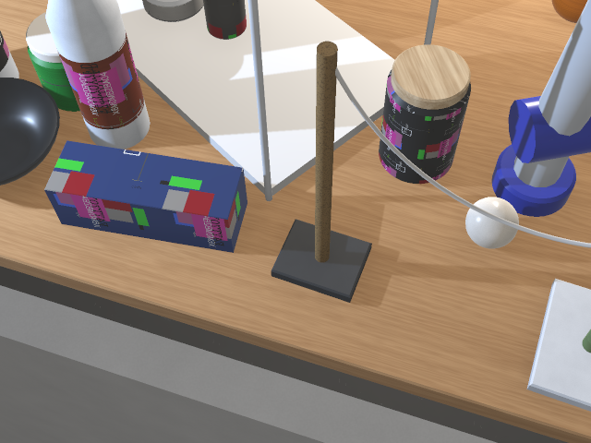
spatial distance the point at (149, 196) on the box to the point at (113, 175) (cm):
5
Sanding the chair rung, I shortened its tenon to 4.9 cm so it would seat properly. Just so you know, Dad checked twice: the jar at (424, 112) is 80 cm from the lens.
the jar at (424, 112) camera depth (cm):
80
